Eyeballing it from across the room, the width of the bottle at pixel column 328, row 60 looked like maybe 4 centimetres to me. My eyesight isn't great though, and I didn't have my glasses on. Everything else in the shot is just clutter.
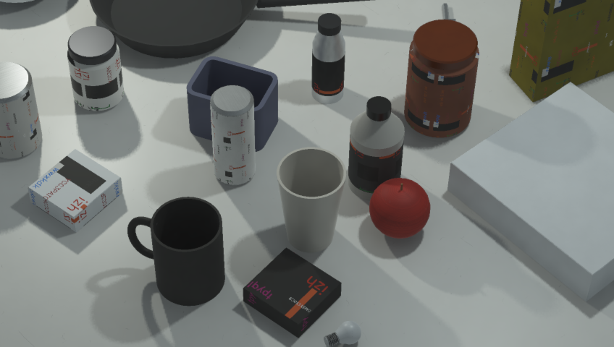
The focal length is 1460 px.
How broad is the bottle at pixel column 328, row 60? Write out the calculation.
Distance ≈ 190.0 cm
Edges: (312, 58), (343, 58)
Span in the image = 343 - 312 = 31 px
Physical span = distance · span in the image / focal length = 190.0 · 31 / 1460 = 4.0 cm
